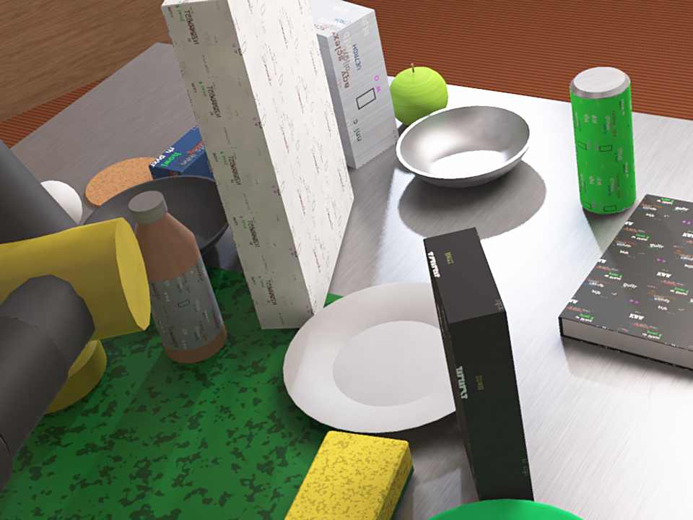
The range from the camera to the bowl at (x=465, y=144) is 1237 mm.
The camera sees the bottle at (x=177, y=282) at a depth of 987 mm.
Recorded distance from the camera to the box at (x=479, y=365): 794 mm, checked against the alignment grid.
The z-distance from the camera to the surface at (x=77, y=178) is 1432 mm.
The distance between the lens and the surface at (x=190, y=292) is 1056 mm.
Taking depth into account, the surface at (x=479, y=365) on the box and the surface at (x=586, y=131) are 393 mm apart.
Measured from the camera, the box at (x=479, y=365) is 794 mm away.
